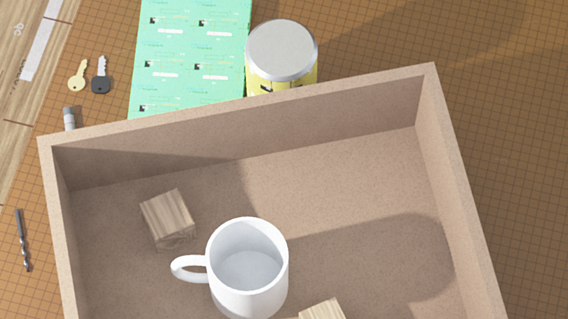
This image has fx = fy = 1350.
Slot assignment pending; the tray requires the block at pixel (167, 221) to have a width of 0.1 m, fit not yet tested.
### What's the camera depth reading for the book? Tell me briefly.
I'd estimate 1.47 m.

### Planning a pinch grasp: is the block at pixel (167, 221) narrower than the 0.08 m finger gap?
Yes.

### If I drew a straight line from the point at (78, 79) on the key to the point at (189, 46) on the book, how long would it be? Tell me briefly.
0.13 m

